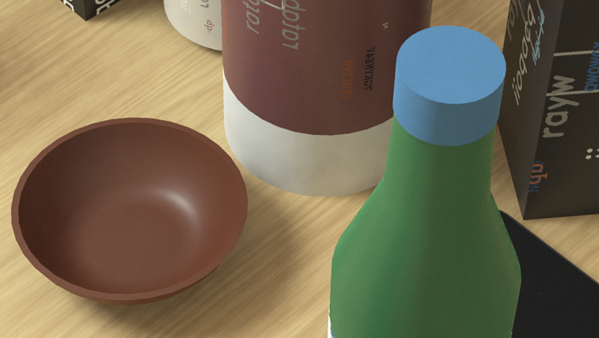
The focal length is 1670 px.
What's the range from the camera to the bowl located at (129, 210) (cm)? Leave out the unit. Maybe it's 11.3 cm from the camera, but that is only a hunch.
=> 71.7
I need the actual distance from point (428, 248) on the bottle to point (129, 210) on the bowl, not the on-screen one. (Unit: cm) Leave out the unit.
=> 25
